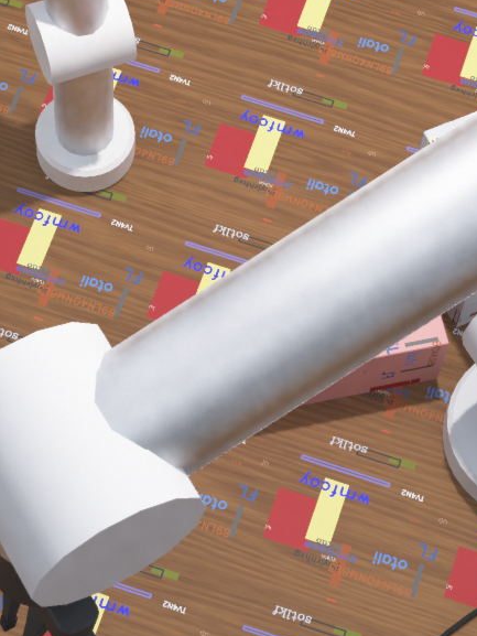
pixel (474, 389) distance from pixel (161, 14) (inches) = 17.8
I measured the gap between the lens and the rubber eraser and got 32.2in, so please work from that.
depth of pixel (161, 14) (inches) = 72.9
